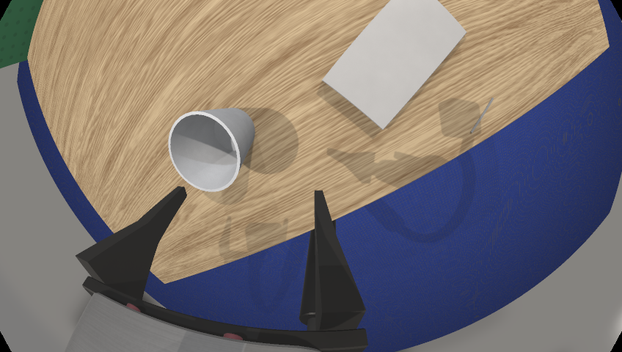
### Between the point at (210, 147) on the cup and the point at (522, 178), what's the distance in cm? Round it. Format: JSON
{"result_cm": 214}

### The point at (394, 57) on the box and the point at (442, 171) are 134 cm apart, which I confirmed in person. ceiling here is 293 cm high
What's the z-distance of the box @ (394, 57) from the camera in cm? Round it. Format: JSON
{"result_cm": 19}

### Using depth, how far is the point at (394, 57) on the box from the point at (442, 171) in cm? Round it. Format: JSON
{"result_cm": 134}

